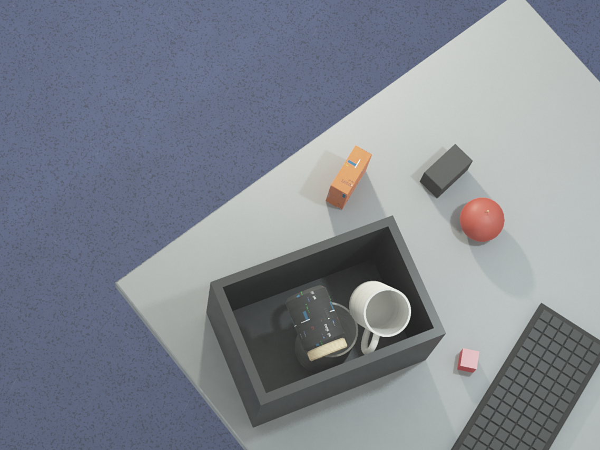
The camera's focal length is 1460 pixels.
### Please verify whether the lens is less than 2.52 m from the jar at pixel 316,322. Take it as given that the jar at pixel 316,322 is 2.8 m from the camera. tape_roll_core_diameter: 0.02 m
No.

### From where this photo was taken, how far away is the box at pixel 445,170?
Roughly 3.13 m.

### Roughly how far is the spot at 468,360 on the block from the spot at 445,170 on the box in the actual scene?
Roughly 0.41 m.

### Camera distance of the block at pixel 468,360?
Roughly 3.02 m.

